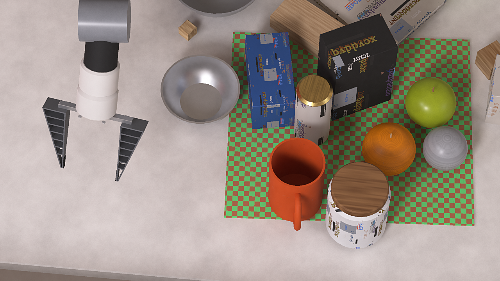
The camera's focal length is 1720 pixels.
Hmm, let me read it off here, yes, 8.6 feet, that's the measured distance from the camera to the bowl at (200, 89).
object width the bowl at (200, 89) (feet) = 0.4
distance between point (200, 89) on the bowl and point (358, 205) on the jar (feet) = 1.2
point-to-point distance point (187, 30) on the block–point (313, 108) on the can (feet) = 1
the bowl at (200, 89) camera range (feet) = 8.6
